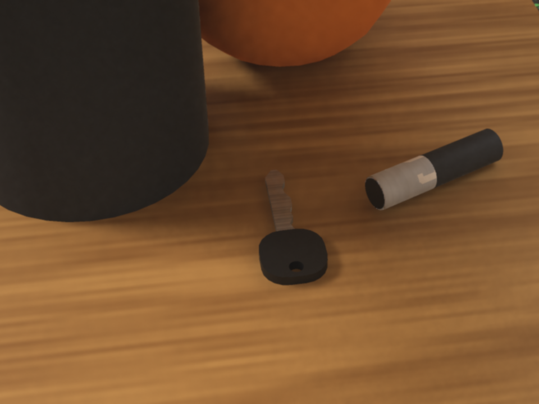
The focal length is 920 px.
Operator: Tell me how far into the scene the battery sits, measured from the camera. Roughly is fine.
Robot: approximately 27 centimetres
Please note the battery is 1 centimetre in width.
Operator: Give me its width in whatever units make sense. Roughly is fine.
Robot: 1 centimetre
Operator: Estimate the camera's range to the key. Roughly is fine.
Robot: approximately 25 centimetres
